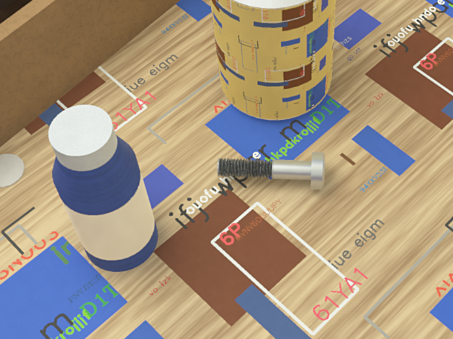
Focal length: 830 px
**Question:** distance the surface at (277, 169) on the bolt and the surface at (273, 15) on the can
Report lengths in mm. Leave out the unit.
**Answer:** 96

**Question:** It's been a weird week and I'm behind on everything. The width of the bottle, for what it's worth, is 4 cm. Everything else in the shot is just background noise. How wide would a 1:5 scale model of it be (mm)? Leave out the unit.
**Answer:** 8

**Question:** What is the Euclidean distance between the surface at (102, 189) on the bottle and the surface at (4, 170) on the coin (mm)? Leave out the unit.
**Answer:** 130

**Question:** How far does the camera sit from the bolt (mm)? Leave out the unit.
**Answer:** 482

